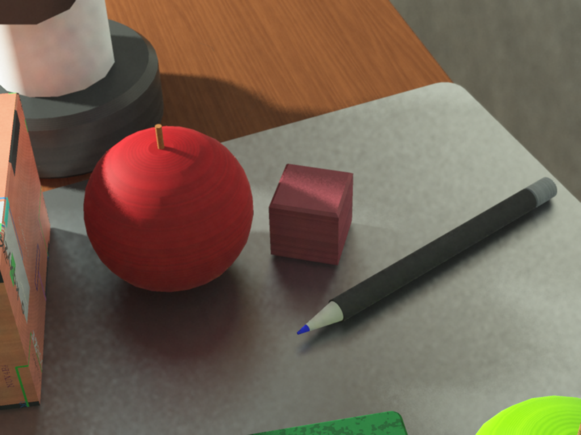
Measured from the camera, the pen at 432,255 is 42 cm away.
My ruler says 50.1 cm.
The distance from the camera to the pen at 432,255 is 50.1 cm.
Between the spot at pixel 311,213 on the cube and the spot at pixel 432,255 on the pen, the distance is 6.4 cm.
